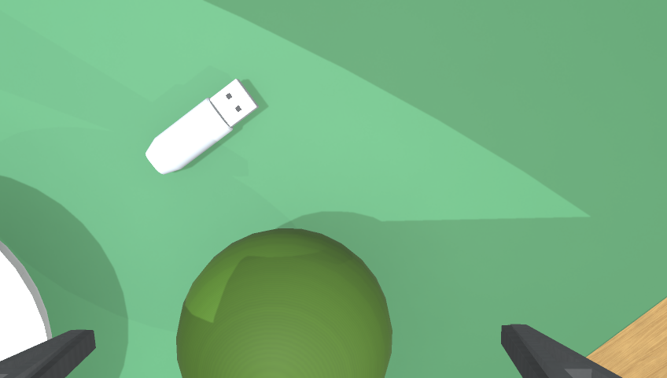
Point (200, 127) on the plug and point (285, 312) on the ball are 7.6 cm apart.
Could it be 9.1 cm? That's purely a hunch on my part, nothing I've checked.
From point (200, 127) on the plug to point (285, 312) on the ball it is 7.6 cm.
